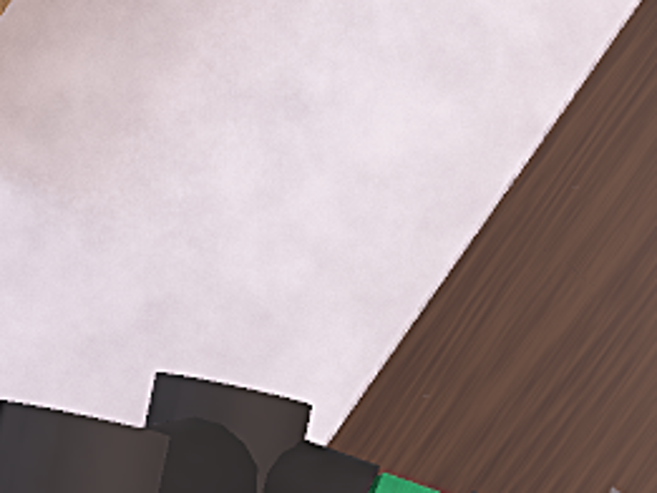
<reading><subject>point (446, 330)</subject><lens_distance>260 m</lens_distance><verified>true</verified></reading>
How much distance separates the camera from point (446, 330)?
I think there's been a mix-up: it looks like 3.59 m, not 260 m.
